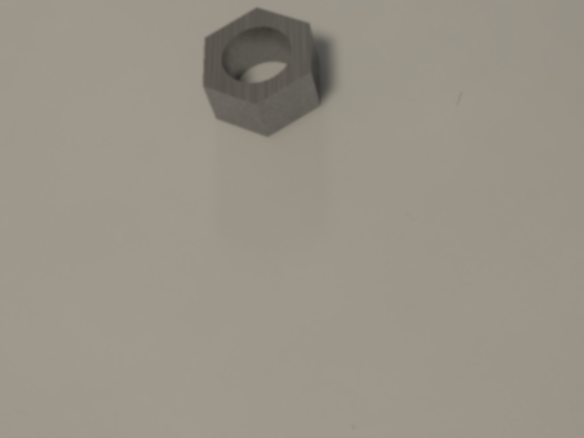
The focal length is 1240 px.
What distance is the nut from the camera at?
around 22.7 centimetres
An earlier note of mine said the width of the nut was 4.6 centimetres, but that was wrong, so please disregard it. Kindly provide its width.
around 2 centimetres
